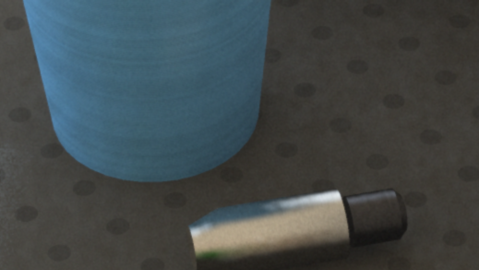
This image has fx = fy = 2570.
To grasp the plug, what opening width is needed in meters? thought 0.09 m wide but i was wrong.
roughly 0.015 meters
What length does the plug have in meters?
About 0.048 meters, I think.
